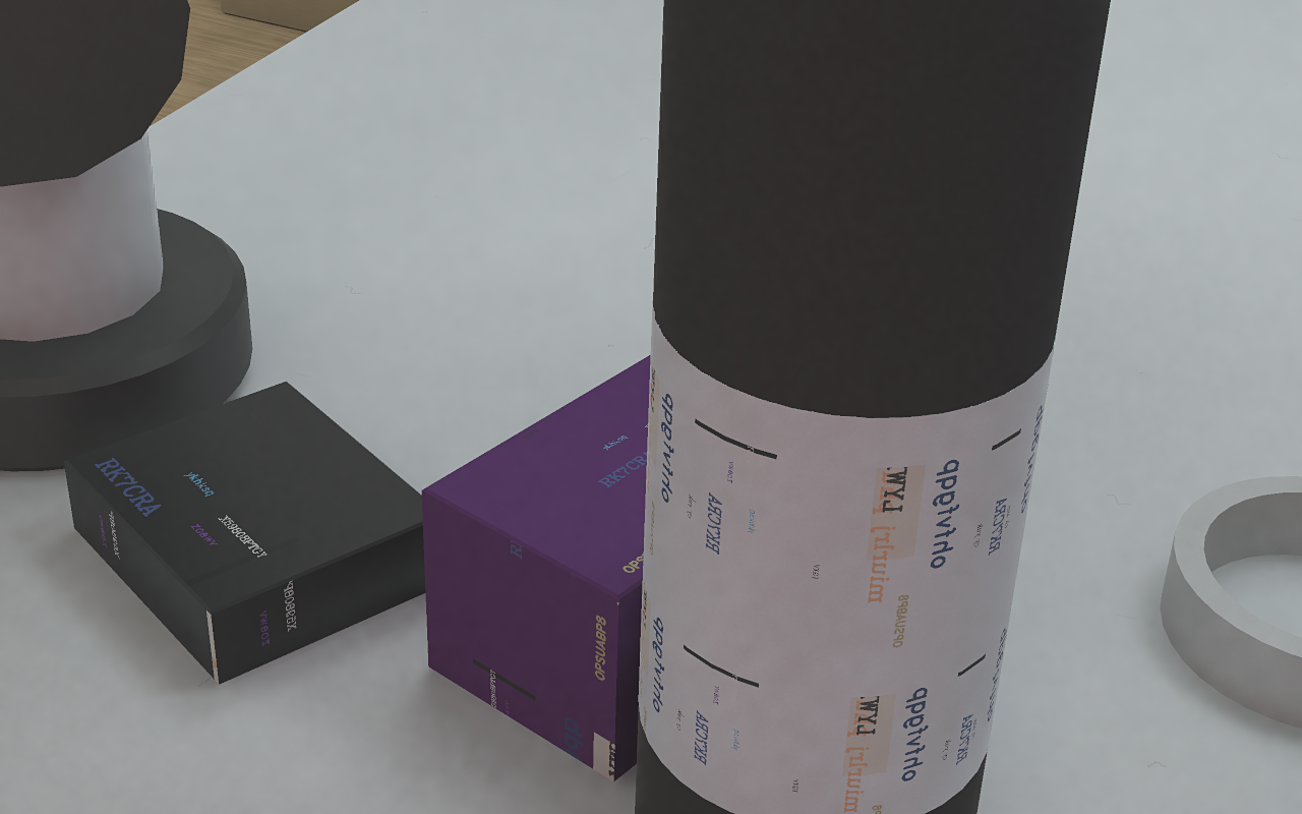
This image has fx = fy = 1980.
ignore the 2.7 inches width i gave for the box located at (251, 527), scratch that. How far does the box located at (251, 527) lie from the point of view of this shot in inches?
22.6
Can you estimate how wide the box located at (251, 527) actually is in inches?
3.3
